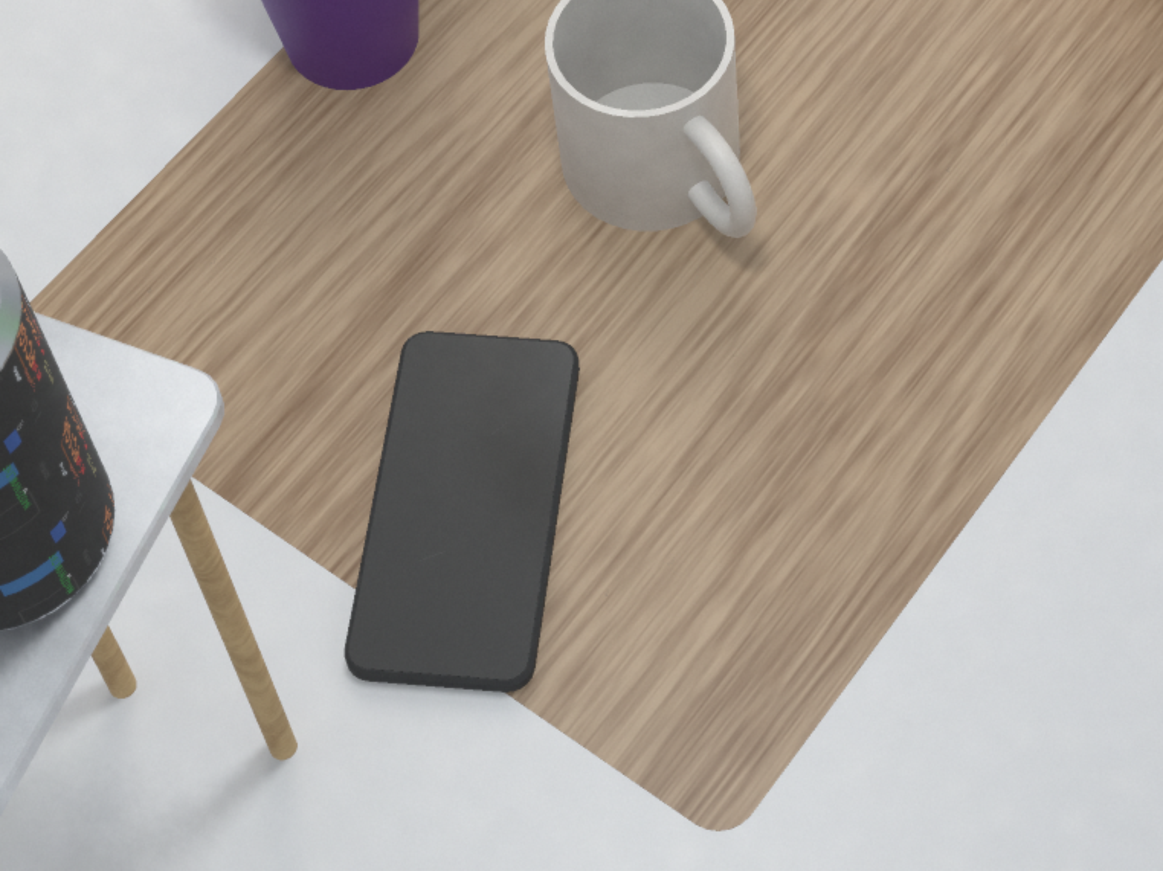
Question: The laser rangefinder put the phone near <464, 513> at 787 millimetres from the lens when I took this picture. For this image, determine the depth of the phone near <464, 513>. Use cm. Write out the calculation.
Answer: Distance from the camera ≈ 78.7 cm (given)
So the depth is 78.7 cm.
